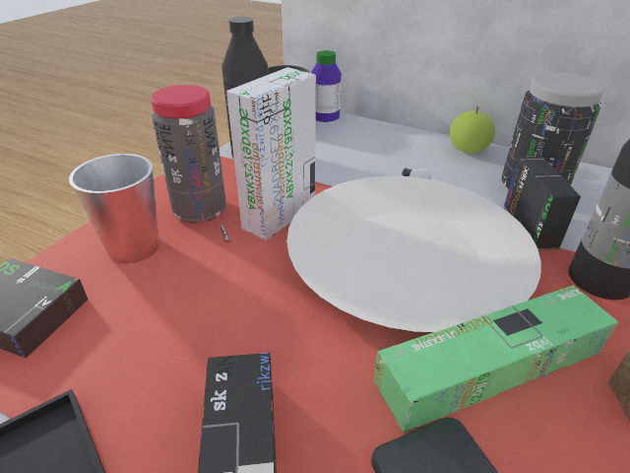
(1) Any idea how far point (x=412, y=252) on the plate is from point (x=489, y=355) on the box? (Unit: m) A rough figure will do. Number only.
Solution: 0.17
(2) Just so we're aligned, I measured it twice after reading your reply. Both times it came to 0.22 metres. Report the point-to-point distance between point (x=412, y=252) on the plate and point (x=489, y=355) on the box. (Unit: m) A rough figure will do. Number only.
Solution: 0.22
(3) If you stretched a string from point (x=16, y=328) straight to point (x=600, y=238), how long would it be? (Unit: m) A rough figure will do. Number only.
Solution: 0.67
